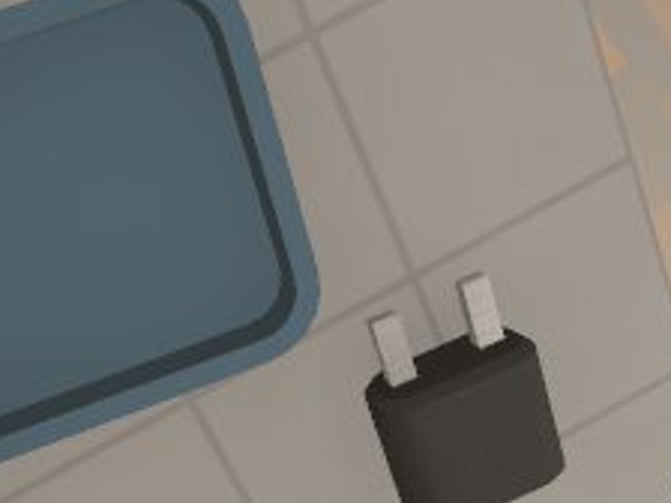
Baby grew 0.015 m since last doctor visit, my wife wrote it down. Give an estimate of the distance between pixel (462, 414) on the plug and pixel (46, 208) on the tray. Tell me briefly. Estimated: 0.1 m.
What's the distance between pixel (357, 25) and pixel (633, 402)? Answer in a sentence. It comes to 0.122 m.
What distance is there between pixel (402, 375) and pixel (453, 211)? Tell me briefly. 0.04 m or so.
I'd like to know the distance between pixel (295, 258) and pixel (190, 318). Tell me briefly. Straight line: 0.028 m.
